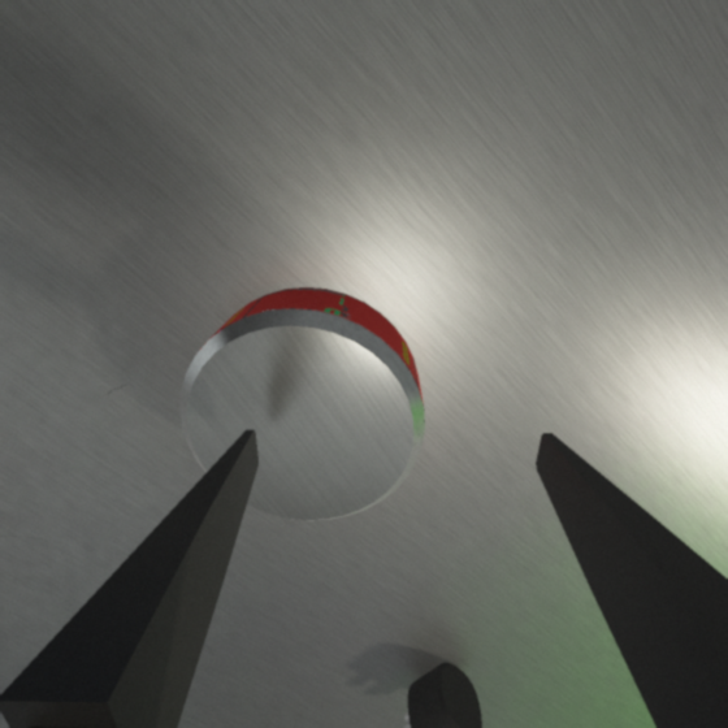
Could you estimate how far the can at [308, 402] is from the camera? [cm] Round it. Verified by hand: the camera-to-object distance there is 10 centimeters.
10 centimeters.
